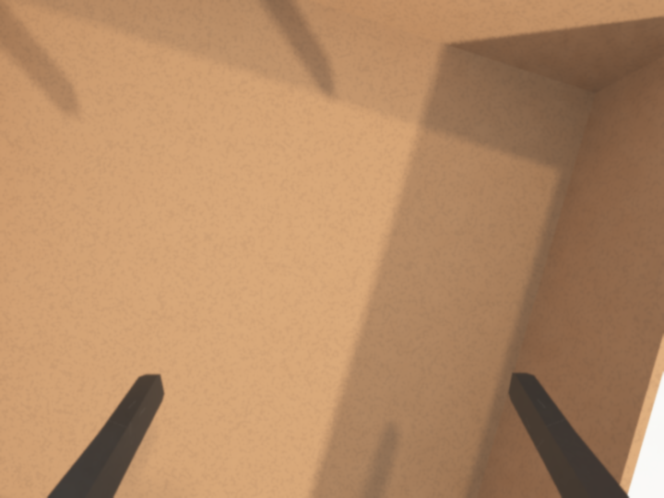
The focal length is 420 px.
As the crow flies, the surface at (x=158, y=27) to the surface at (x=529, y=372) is 18.5 centimetres.
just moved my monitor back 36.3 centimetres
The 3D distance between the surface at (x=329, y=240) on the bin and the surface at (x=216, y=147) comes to 5.4 centimetres.
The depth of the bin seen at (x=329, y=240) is 15.8 centimetres.
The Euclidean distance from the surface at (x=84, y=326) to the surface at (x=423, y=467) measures 13.7 centimetres.
